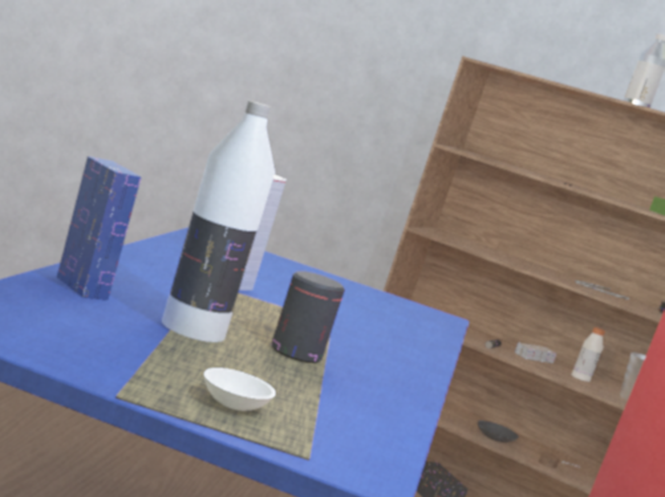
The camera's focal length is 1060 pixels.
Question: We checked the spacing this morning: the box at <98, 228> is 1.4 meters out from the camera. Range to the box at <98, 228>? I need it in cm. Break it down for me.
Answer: Depth ≈ 140.0 cm, as given
No estimate is needed, so the answer is 140.0 cm.
